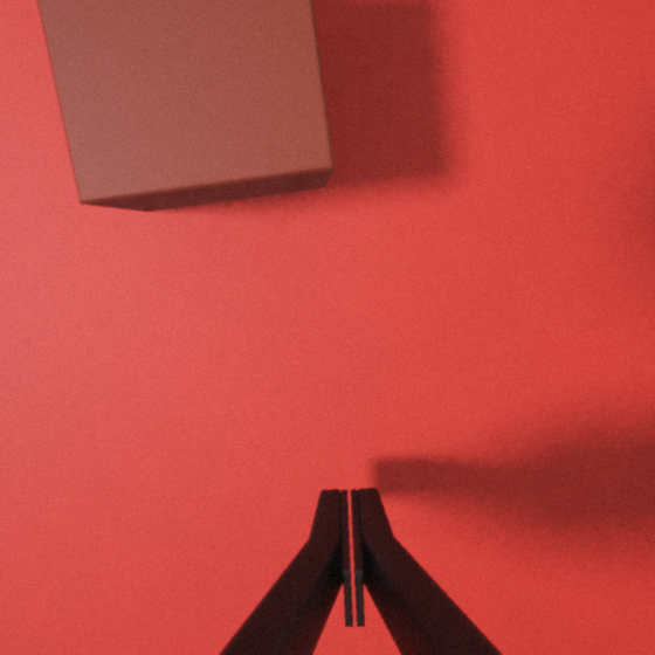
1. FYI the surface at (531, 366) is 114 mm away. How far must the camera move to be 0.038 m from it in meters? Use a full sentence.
That comes to 0.076 m.
